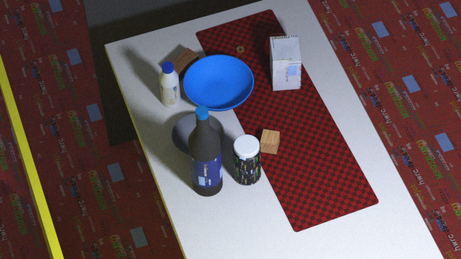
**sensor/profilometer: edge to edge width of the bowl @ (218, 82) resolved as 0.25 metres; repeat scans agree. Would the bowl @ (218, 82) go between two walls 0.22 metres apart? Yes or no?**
no

